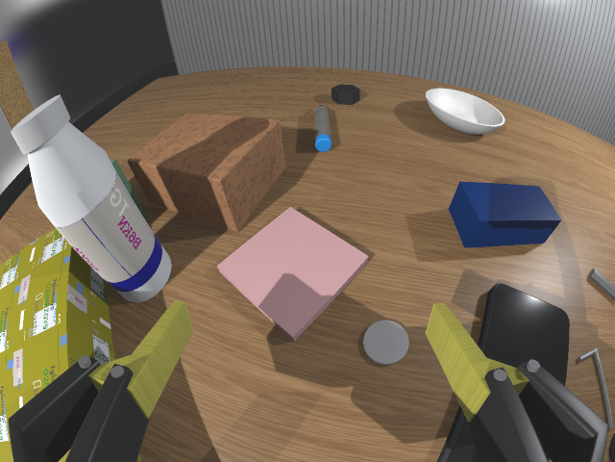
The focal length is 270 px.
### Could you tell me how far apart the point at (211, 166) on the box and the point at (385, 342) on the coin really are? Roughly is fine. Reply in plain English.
Going straight from the point at (211, 166) on the box to the point at (385, 342) on the coin covers 0.15 m.

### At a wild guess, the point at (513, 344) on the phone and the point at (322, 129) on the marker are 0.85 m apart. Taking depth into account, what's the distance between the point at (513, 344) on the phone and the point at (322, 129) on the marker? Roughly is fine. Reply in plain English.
The 3D distance between the point at (513, 344) on the phone and the point at (322, 129) on the marker comes to 0.24 m.

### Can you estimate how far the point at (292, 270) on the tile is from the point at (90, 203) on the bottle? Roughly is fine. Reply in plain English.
As the crow flies, the point at (90, 203) on the bottle to the point at (292, 270) on the tile is 0.12 m.

